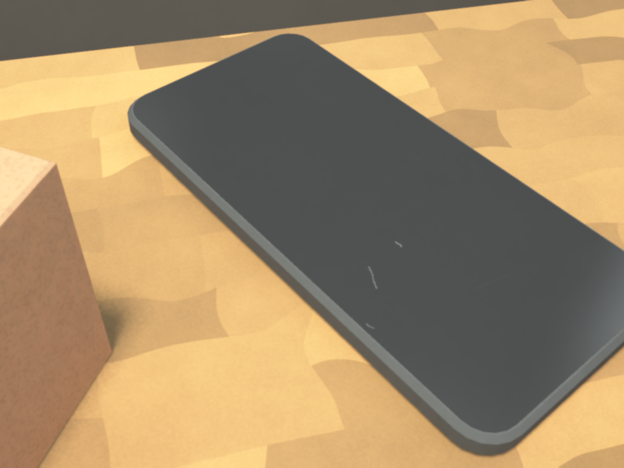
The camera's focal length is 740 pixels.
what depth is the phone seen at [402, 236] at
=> 19.9 cm
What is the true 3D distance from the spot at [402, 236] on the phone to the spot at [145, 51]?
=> 12.8 cm
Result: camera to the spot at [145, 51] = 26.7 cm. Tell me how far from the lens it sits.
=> 26.7 cm
